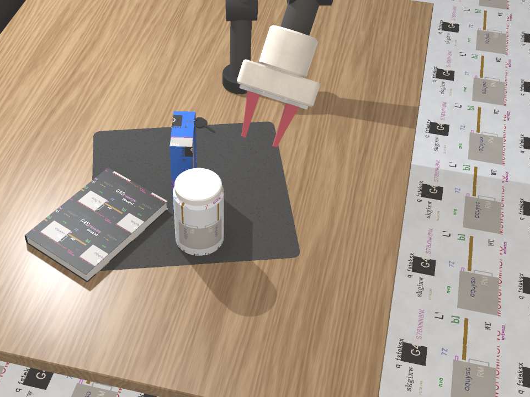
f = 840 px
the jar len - 0.5ft
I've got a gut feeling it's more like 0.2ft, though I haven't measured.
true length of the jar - 0.5ft
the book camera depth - 5ft
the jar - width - 0.3ft
